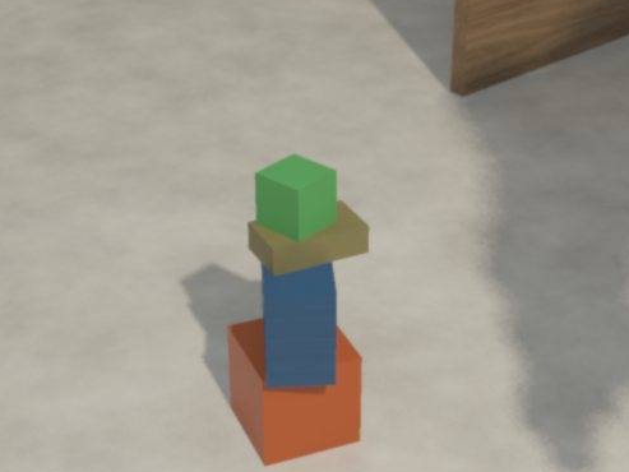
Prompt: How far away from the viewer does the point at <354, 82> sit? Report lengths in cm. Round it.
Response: 102 centimeters

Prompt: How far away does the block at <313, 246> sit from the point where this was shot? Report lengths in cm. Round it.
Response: 58 centimeters

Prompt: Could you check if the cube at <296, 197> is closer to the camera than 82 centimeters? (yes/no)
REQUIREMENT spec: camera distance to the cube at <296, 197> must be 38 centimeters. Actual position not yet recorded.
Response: yes

